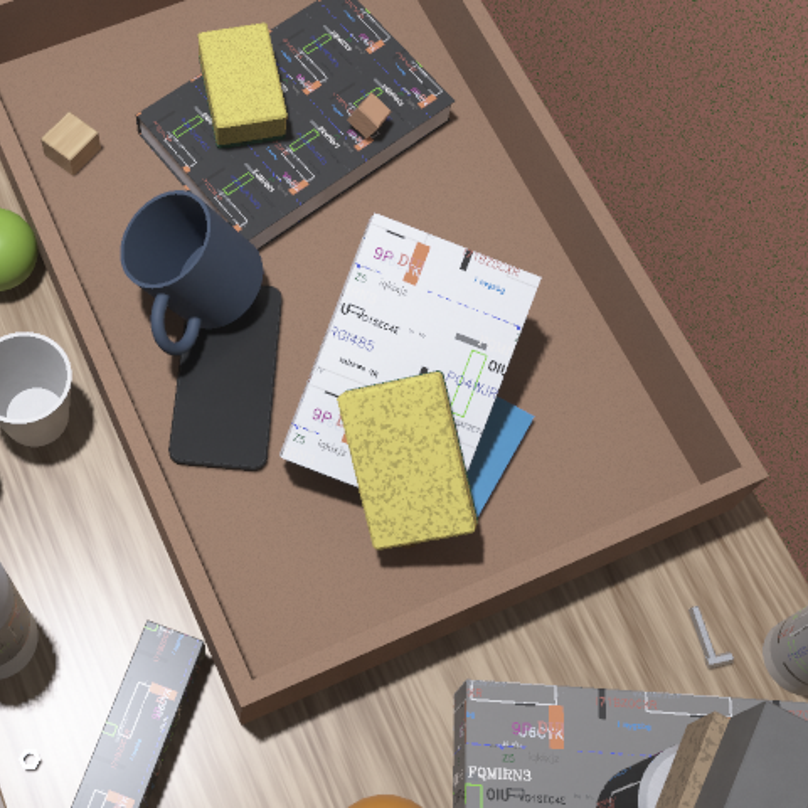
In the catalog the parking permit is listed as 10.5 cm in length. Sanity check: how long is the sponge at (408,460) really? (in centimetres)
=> 11.4 cm
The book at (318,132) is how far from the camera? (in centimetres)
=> 110 cm
